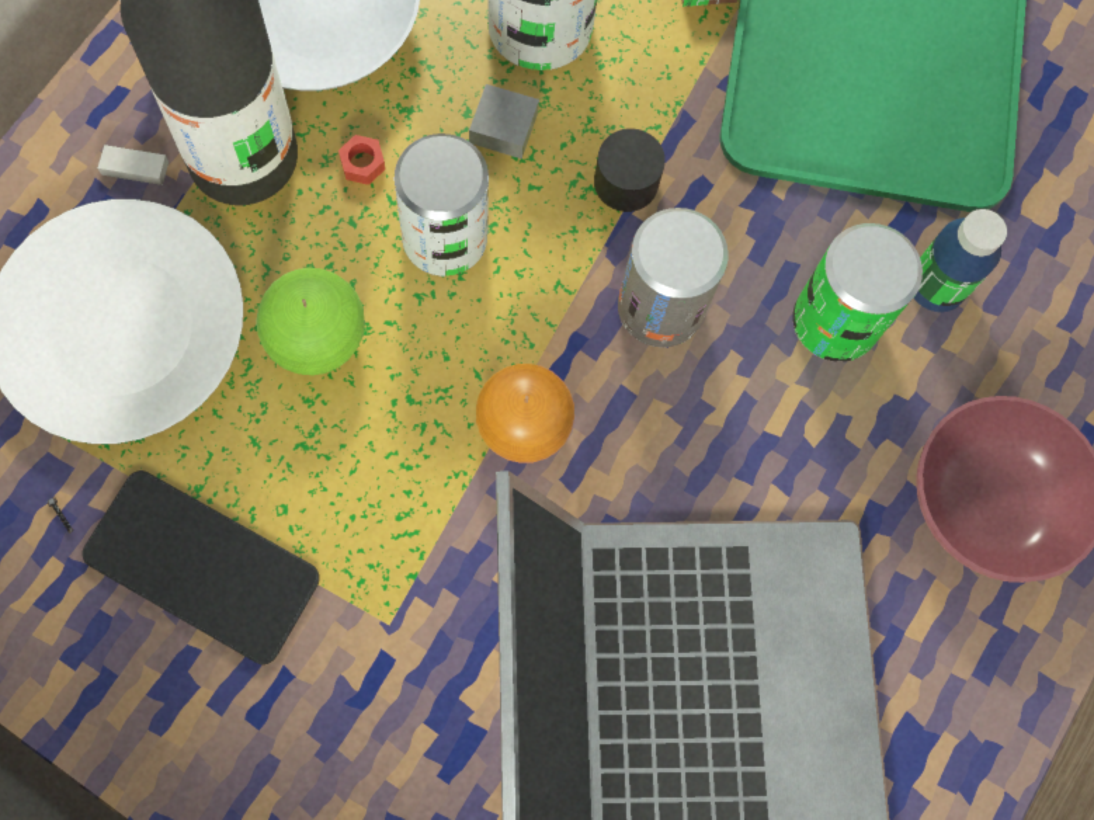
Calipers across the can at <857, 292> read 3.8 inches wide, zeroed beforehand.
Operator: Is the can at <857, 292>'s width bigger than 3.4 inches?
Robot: Yes
